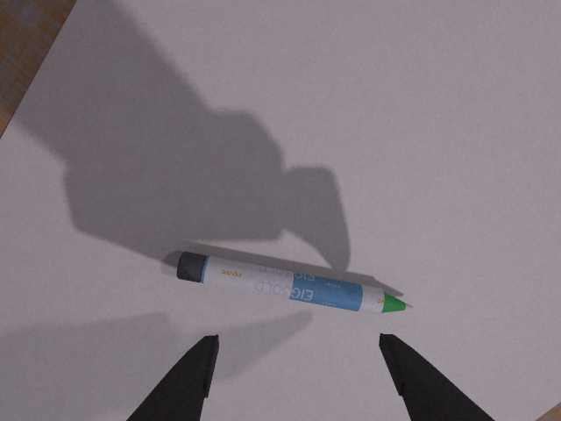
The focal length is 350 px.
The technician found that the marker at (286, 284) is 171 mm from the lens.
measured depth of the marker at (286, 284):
171 mm.
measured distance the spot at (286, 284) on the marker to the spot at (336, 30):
117 mm.
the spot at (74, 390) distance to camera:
207 mm.
